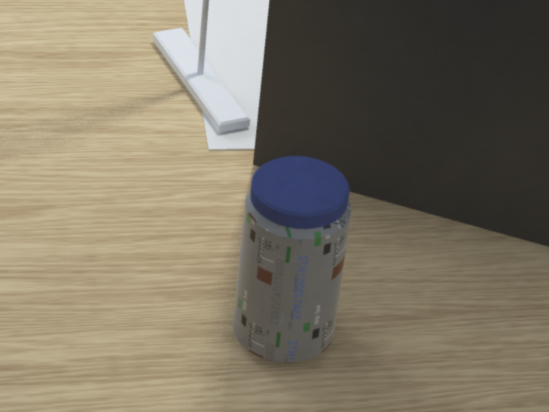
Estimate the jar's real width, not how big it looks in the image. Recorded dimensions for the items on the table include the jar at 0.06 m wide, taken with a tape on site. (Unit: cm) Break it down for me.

True size = 6.0 cm (given)
Answer: 6.0 cm
